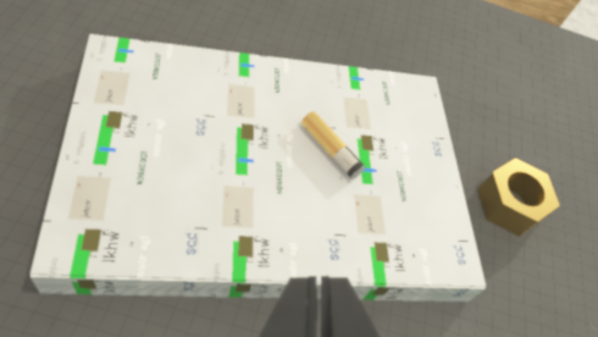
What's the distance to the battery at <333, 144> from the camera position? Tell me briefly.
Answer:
Close to 11.2 inches.
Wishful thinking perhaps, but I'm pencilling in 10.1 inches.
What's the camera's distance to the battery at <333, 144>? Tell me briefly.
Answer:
The depth is 11.2 inches.
